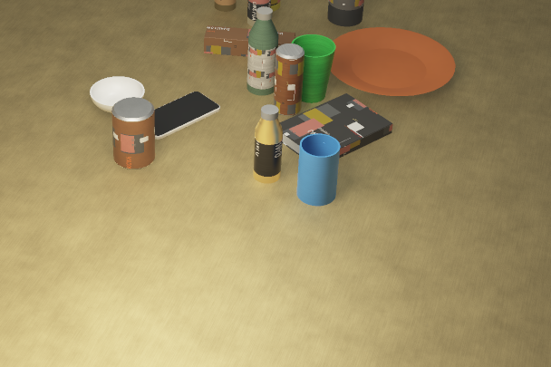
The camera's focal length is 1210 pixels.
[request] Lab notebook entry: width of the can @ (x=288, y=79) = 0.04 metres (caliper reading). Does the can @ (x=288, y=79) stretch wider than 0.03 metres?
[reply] Yep.
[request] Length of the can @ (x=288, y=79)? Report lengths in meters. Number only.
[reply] 0.11
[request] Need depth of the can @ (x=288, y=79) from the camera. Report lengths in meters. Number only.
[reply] 1.77
